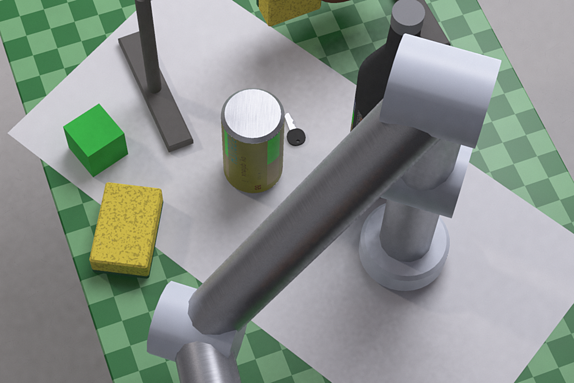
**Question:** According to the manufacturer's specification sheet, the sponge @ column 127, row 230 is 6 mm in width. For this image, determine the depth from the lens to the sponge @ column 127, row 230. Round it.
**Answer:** 133 centimetres

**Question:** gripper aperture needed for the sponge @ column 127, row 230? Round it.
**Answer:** I think there's been a mix-up: it looks like 6 centimetres, not 6 mm.

